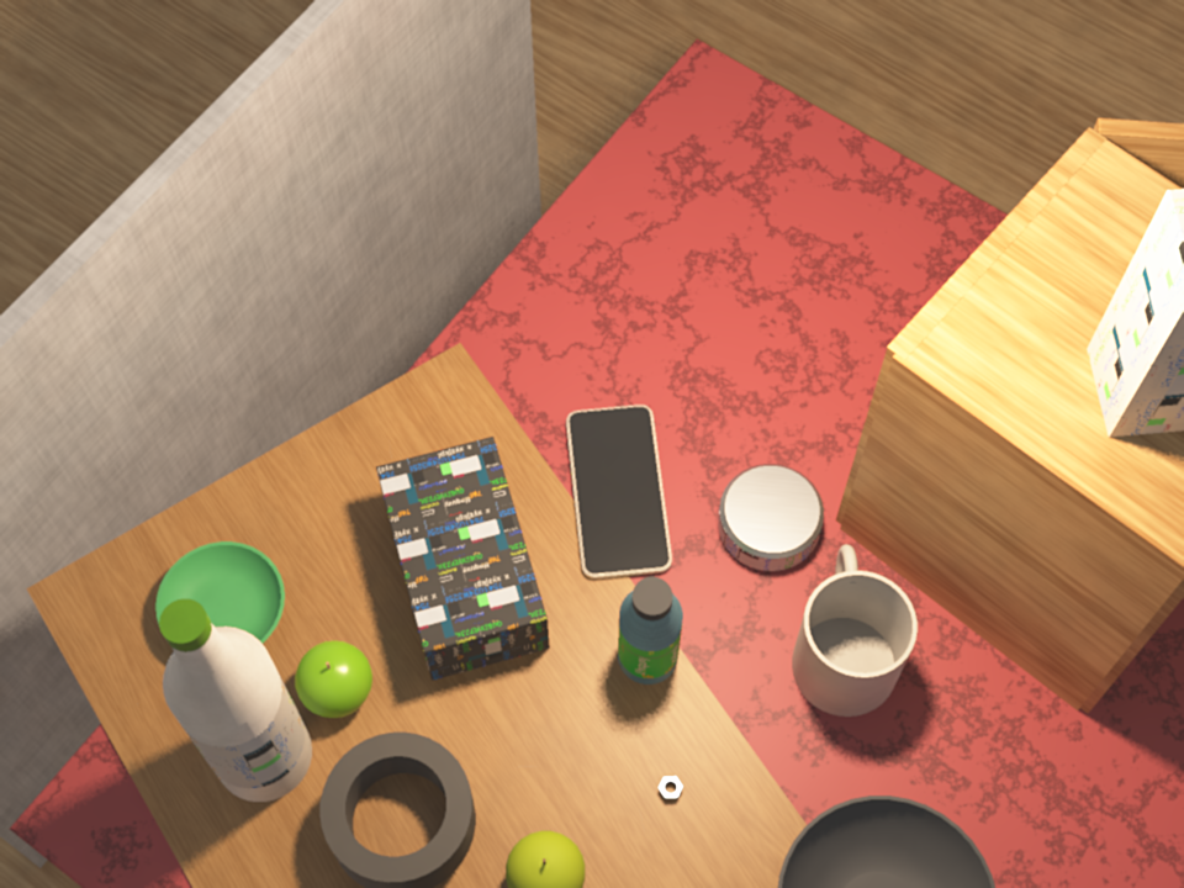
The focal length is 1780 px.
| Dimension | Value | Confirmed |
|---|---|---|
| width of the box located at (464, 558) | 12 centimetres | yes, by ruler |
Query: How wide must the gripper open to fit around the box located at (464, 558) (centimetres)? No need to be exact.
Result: 12 centimetres
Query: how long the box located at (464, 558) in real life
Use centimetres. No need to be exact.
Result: 21 centimetres
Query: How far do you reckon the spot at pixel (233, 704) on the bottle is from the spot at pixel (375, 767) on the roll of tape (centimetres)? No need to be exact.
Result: 23 centimetres
